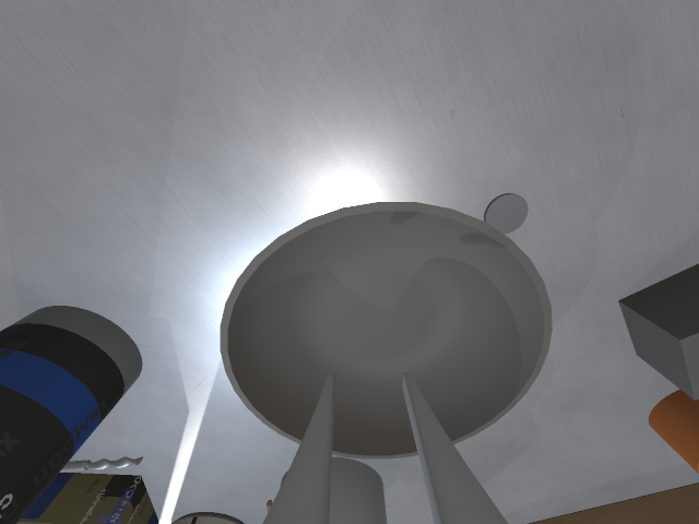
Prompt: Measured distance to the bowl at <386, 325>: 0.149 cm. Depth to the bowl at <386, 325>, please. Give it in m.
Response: That 0.149 cm doesn't fit this picture. I'd estimate 0.149 m.

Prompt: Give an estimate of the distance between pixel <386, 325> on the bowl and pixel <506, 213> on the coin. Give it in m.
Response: 0.078 m

